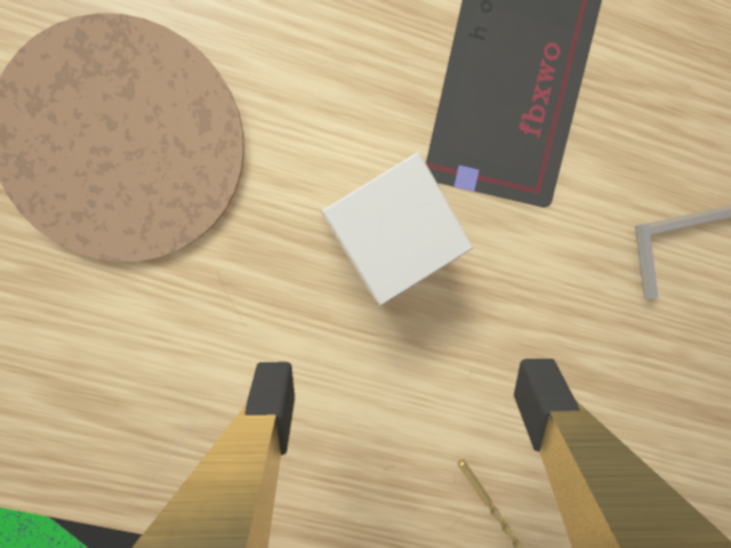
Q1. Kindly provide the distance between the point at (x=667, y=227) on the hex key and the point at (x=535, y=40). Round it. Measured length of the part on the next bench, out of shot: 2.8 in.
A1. ~4 in

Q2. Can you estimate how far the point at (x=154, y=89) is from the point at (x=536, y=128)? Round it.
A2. ~6 in

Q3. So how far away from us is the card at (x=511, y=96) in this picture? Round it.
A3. ~8 in

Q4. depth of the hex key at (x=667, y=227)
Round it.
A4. ~8 in

